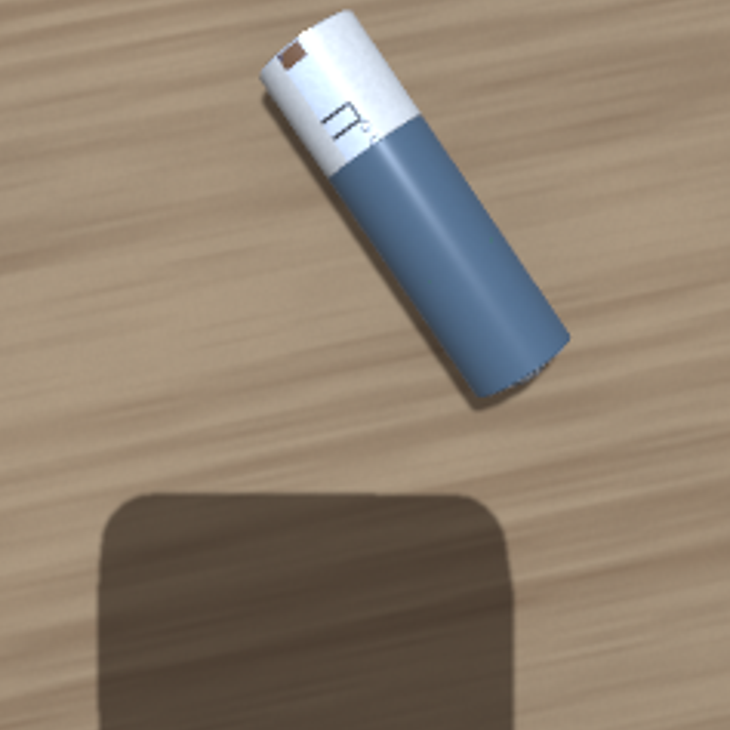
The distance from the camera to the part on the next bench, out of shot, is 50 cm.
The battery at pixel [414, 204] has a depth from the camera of 14 cm.
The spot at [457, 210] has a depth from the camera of 14 cm.
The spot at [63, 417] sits 15 cm from the camera.
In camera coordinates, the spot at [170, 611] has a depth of 15 cm.
